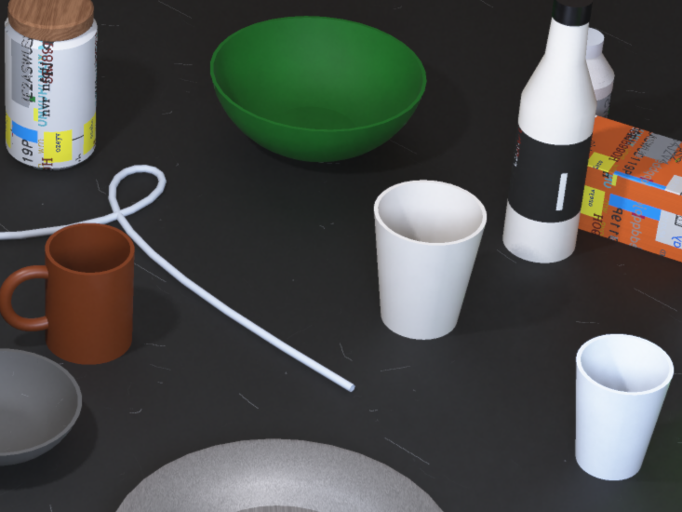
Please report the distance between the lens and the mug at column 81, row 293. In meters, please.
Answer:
1.88
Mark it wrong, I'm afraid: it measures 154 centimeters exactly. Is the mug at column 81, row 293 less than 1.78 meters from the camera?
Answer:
yes
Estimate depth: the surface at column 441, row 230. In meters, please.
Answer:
1.63
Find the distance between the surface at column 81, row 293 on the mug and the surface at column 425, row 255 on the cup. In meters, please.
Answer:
0.21
